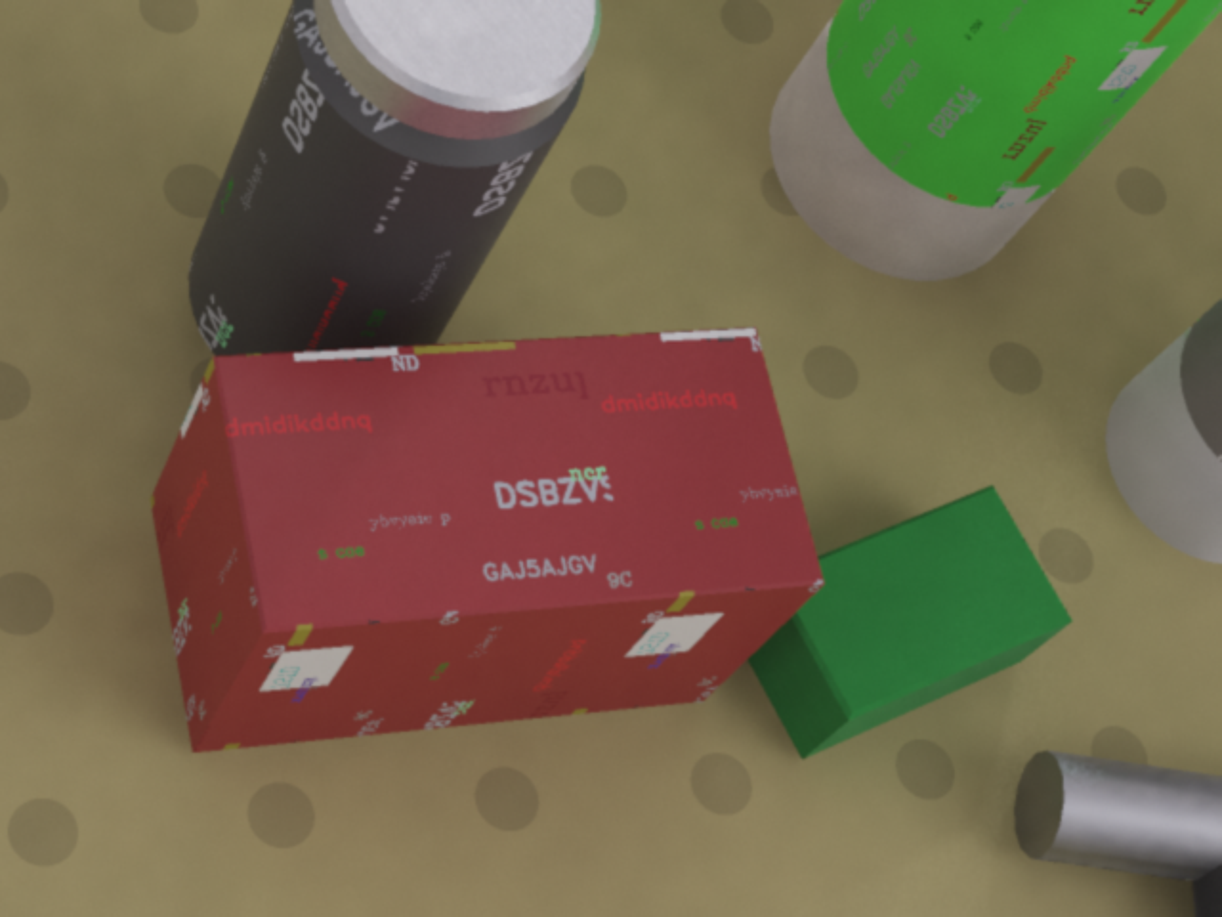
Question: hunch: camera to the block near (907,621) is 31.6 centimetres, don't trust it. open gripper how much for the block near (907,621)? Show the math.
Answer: Distance from the camera ≈ 66.9 cm
Opposite edges: (864, 537), (935, 698)
Size in the image = √((935 − 864)² + (698 − 537)²) = 176 px
Focal length ≈ 2730 px
True size = distance from the camera × size in the image / focal length = 66.9 × 176 / 2730 = 4.3 cm
